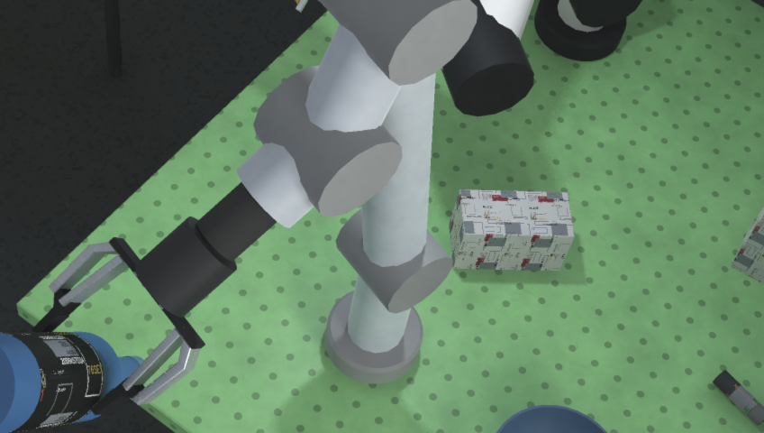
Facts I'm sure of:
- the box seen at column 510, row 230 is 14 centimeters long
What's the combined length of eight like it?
112 centimeters.
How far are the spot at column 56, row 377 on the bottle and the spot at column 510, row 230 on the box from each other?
63.6 centimeters.
